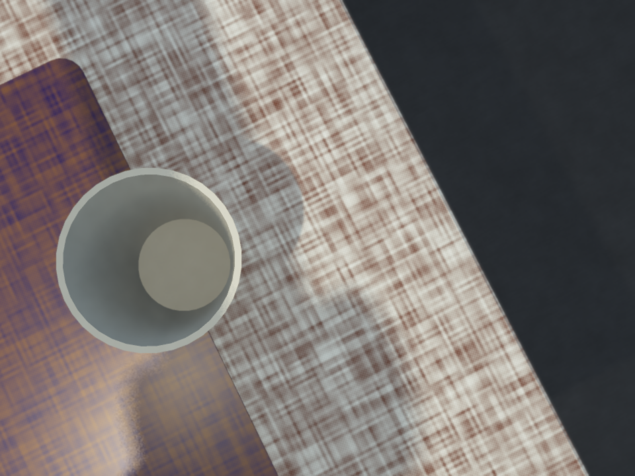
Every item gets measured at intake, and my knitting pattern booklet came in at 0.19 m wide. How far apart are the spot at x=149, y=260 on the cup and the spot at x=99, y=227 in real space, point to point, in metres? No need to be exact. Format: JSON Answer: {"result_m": 0.06}
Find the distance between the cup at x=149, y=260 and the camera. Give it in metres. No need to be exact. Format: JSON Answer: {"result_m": 0.4}
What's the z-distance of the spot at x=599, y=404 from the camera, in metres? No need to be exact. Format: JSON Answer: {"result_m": 1.29}
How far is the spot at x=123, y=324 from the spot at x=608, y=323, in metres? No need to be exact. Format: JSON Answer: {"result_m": 1.15}
